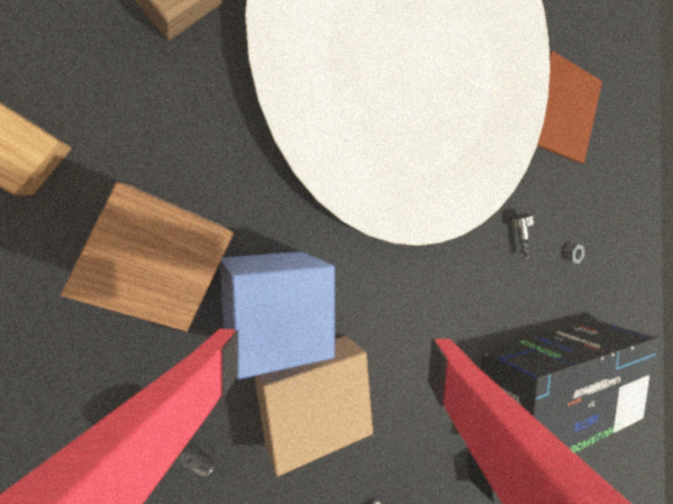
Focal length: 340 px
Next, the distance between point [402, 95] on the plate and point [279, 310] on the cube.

18 cm

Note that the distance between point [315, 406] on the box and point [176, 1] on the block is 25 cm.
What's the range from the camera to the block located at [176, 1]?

17 cm

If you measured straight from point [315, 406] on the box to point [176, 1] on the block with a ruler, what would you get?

25 cm

